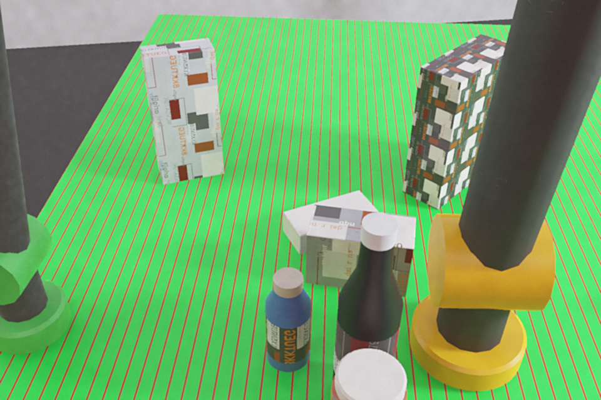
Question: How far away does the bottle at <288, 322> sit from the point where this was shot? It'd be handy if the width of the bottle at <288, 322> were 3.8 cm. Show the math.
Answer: Real size ≈ 4.6 cm
Endpoints: (265, 320), (310, 320)
Size in pixels = 310 − 265 = 45 px
Focal length ≈ 630 px
Distance = focal length × real size / size in pixels = 630 × 4.6 / 45 = 64.4 cm
